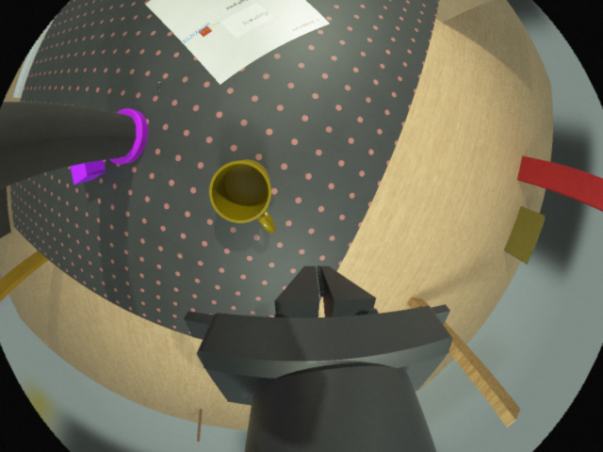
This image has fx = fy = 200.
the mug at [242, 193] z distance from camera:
0.28 metres
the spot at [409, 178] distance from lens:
1.05 metres
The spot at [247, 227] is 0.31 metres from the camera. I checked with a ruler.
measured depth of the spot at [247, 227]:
0.31 metres
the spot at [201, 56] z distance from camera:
0.2 metres
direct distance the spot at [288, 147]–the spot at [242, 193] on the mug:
0.1 metres
